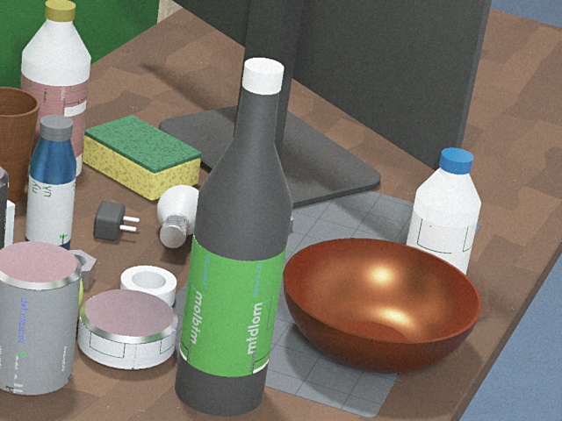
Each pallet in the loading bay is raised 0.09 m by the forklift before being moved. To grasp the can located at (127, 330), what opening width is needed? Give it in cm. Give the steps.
Depth ≈ 138.4 cm
Endpoints: (79, 324), (176, 336)
Span in the image = √((176 - 79)² + (336 - 324)²) = 98 px
Focal length ≈ 1610 px
Physical span = depth × span in the image / focal length = 138.4 × 98 / 1610 = 8.4 cm
